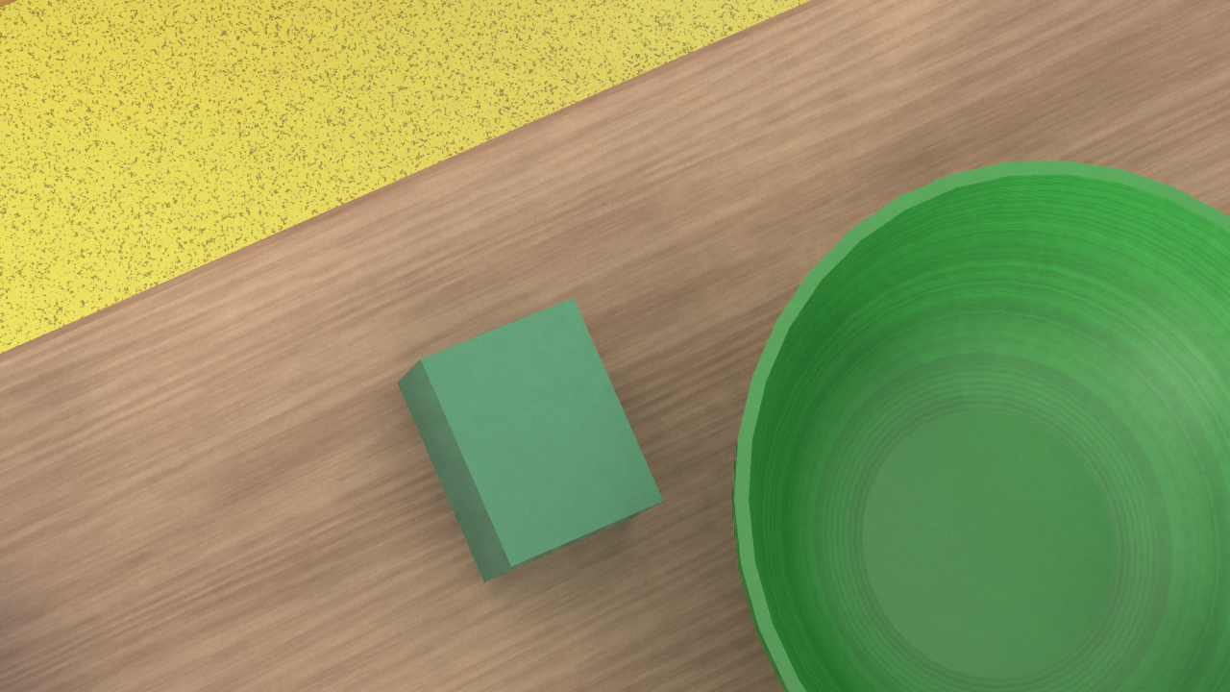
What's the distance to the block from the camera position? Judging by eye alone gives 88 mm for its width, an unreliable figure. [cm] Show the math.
True span: about 4.2 cm
Edges: (438, 477), (617, 399)
Span in the image = sqrt((617 - 438)^2 + (477 - 399)^2) = 195 px
Focal length: about 2960 px
Distance from the camera = focal length * true span / span in the image = 2960 * 4.2 / 195 = 63.8 cm
